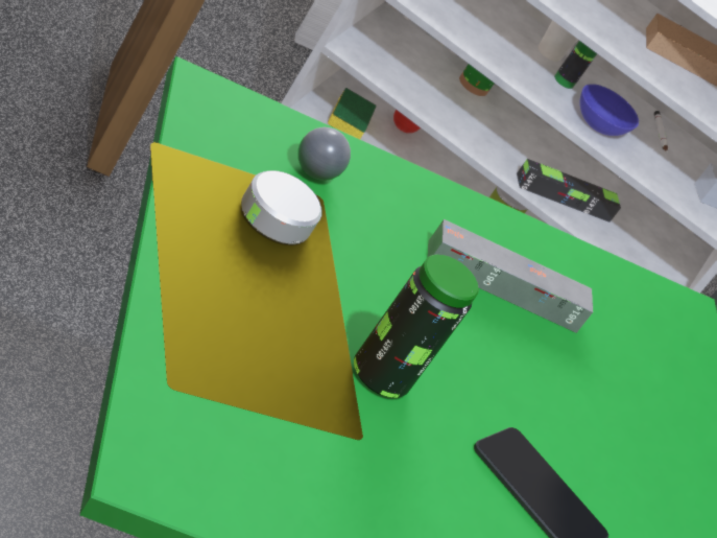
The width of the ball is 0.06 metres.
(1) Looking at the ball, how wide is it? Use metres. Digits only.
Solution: 0.06
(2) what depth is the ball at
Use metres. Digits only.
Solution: 2.16
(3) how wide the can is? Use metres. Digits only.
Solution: 0.08
